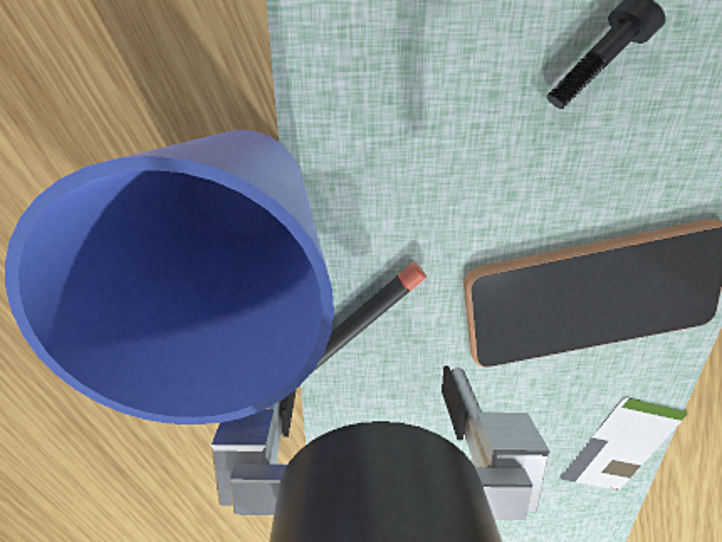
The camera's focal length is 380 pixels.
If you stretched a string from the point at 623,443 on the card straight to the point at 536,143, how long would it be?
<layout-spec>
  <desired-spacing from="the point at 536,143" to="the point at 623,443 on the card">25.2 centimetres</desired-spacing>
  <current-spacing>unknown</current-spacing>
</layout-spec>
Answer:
My estimate is 24.2 centimetres.
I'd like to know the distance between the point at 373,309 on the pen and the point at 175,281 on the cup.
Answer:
I get 10.5 centimetres.
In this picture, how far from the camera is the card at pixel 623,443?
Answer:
Estimated at 30.8 centimetres.
